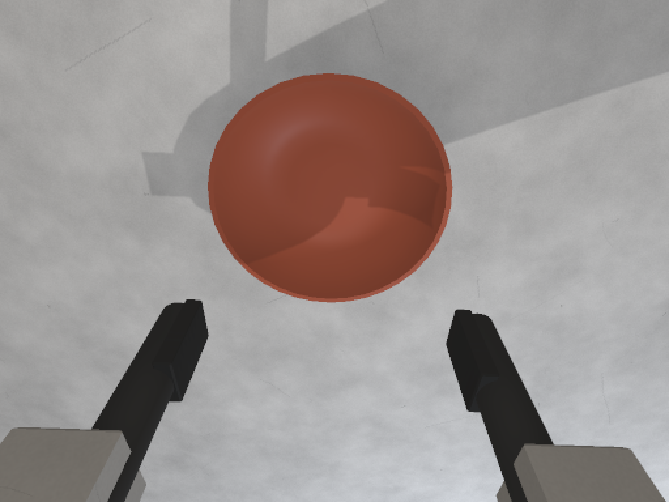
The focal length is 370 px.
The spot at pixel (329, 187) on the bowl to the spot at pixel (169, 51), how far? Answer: Just about 112mm.
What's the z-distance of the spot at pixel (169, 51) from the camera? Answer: Its depth is about 195mm.
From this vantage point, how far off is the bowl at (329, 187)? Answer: Roughly 227mm.
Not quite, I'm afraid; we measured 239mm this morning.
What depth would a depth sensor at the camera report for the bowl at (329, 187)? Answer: 239mm.
